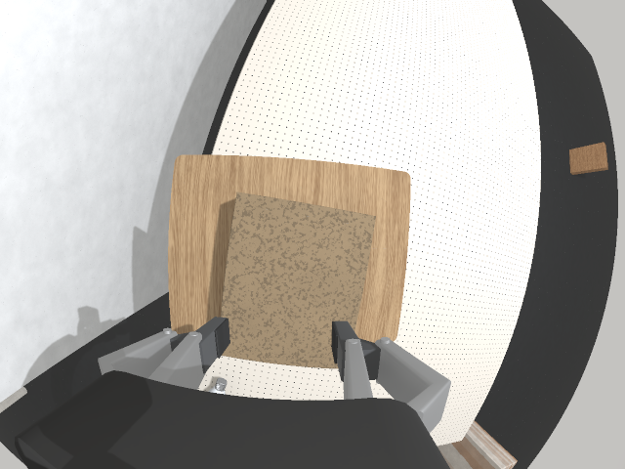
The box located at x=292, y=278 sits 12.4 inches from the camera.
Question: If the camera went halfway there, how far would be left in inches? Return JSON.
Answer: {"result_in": 6.2}

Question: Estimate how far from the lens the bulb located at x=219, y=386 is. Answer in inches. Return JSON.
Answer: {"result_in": 12.9}

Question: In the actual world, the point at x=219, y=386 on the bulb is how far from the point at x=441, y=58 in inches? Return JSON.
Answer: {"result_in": 27.9}

